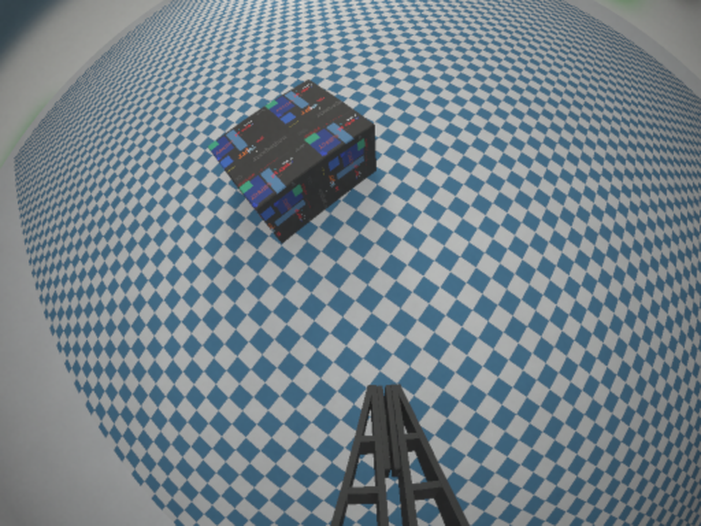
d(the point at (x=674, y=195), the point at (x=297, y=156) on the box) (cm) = 44.4
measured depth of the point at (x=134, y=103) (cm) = 35
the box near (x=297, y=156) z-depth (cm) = 19.8
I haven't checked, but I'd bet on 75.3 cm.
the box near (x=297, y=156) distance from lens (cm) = 19.8
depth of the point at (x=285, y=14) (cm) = 38.3
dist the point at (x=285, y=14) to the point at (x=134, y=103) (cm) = 28.3
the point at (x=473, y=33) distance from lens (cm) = 32.7
